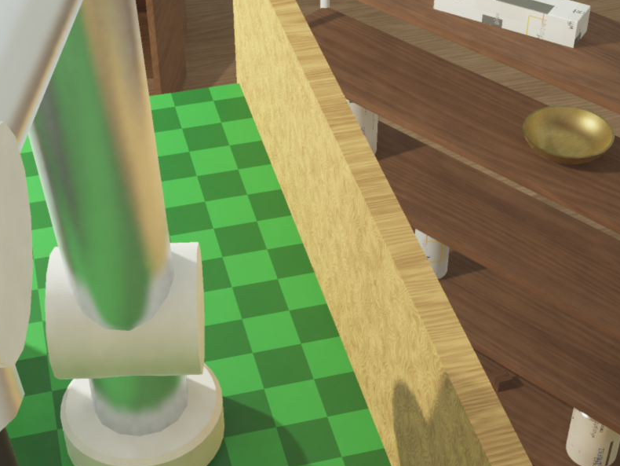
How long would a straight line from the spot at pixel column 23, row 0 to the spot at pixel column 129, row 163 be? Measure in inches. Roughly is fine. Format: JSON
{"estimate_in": 7}

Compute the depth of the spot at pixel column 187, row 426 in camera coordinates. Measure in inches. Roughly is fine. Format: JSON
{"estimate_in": 32}

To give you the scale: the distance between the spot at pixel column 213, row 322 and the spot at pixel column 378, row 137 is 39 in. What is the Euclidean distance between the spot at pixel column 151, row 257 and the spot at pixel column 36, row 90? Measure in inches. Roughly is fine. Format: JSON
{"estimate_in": 10}

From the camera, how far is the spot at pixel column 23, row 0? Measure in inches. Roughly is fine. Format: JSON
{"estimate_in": 18}

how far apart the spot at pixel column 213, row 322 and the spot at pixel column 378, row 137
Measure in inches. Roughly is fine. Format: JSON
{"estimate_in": 39}

